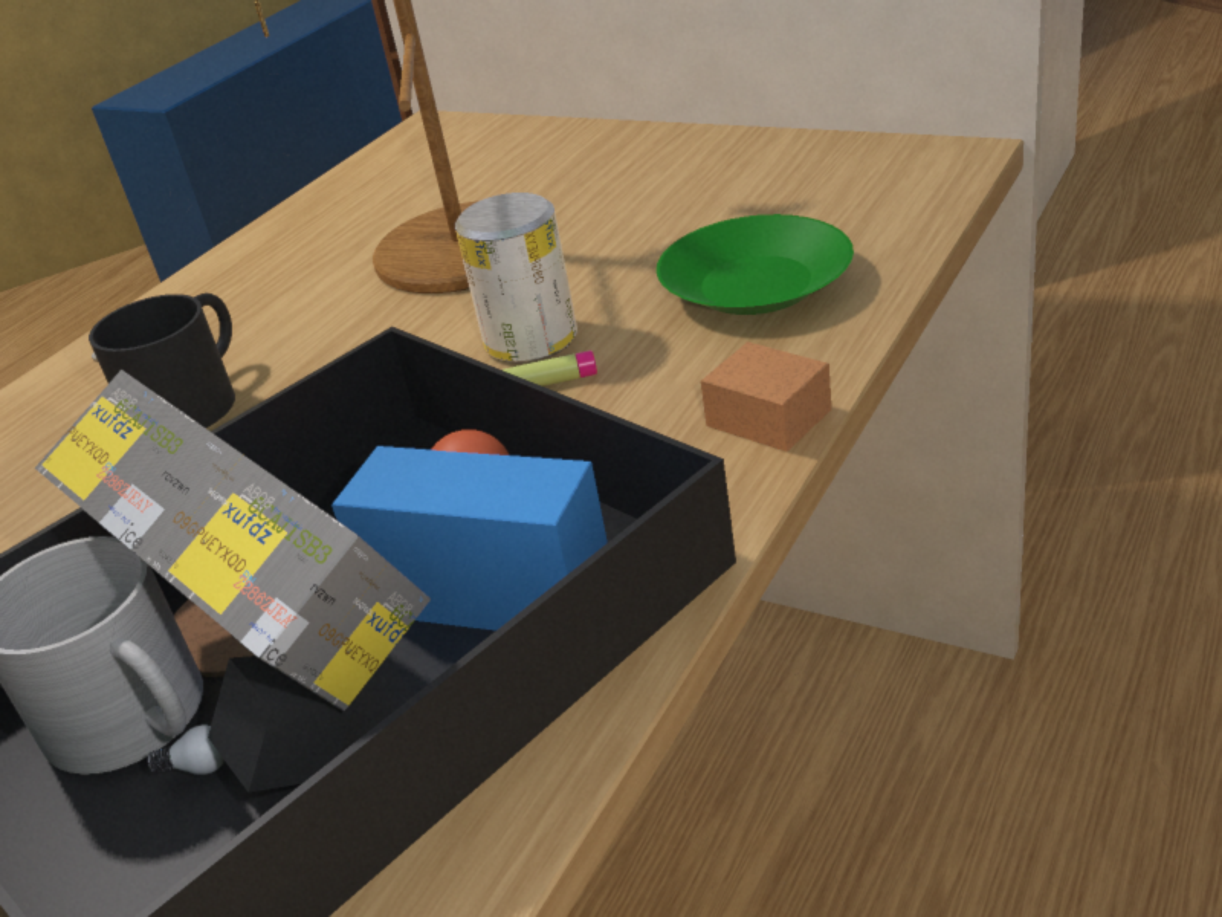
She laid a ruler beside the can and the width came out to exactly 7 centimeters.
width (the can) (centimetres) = 7
